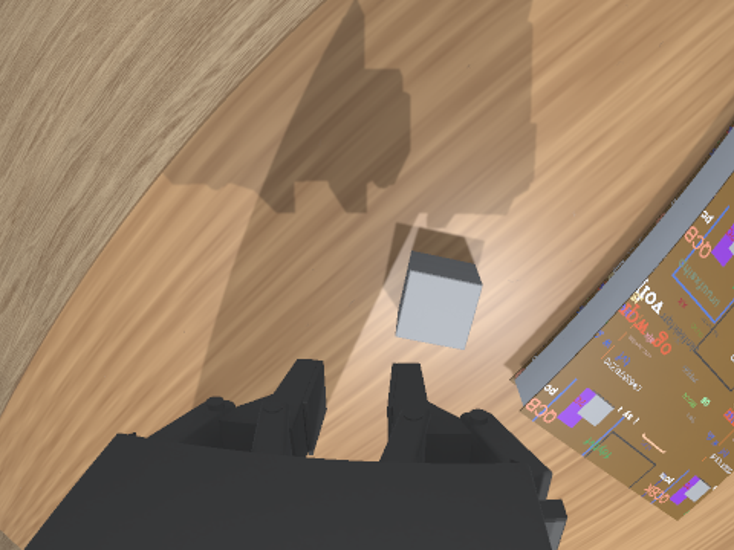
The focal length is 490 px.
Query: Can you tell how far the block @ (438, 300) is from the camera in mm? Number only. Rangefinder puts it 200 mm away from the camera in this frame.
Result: 200
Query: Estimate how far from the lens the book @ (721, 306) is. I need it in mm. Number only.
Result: 188
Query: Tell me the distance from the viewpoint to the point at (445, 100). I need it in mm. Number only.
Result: 203
